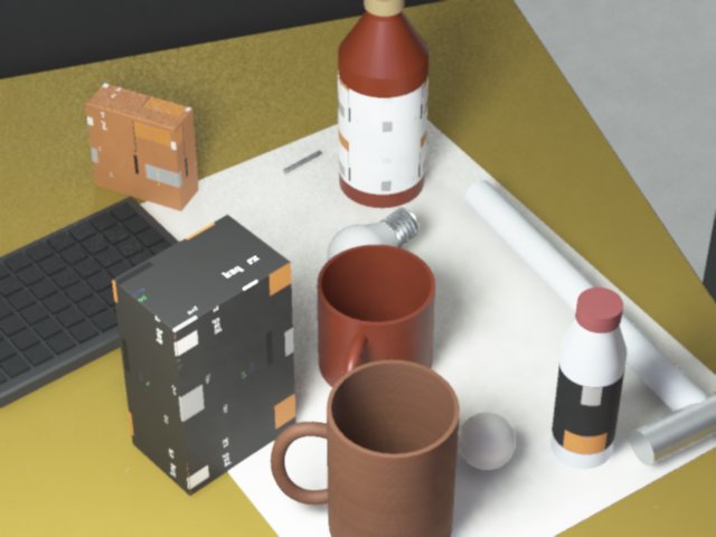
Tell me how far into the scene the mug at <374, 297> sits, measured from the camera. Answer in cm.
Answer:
Around 131.1 centimetres.
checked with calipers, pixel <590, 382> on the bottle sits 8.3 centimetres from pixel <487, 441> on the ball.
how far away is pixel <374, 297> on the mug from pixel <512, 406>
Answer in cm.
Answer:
Around 13.2 centimetres.
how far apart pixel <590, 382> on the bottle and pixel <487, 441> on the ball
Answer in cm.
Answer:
8.3 centimetres.
